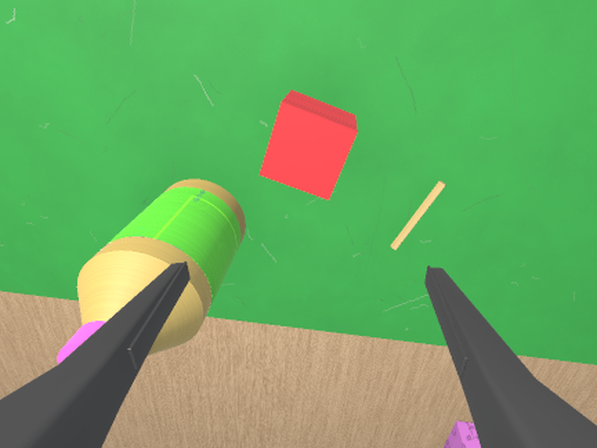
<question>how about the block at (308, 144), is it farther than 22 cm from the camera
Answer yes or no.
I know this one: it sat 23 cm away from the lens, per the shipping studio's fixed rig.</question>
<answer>Yes.</answer>
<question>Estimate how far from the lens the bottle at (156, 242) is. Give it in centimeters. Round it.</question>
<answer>The camera is 22 cm from the bottle at (156, 242).</answer>
